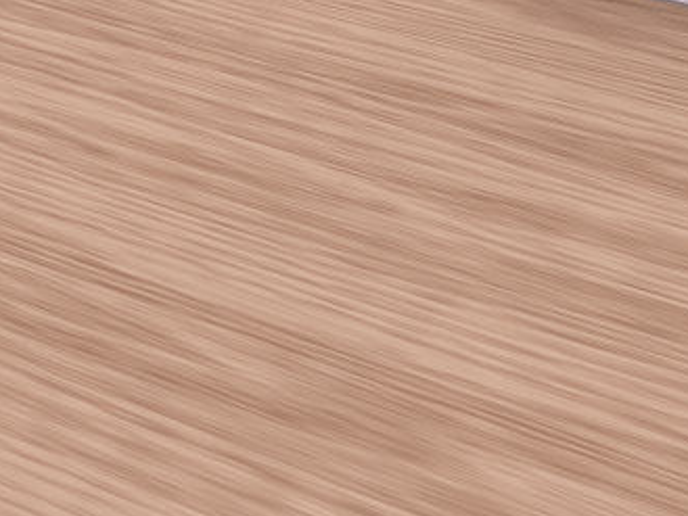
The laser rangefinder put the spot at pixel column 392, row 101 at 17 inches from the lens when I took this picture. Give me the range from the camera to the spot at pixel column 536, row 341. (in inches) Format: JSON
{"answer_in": 13.8}
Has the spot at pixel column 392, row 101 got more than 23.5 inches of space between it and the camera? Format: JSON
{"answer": false}
